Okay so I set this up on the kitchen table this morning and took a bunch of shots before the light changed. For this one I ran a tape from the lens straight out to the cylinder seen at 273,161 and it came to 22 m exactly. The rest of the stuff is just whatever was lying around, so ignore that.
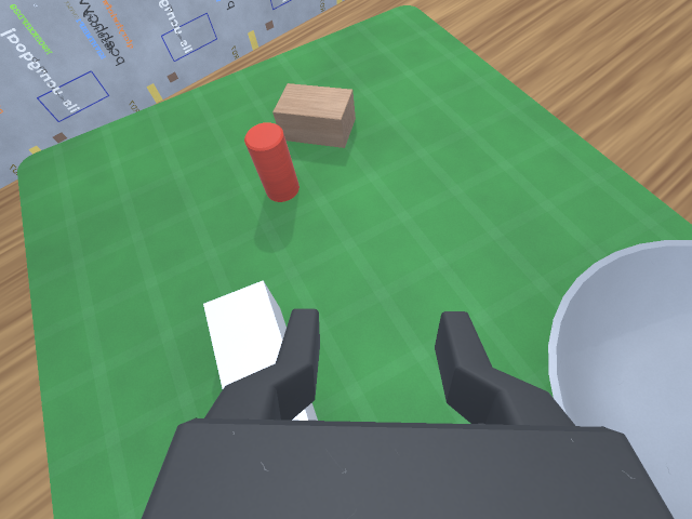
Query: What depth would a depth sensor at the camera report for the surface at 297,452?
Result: 7 cm.
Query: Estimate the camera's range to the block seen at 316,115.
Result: 25 cm.
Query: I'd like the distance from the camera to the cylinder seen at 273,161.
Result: Roughly 21.8 cm. The 22 m figure must have the wrong number or unit.
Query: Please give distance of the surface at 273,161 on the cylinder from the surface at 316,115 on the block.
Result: 5.4 cm.
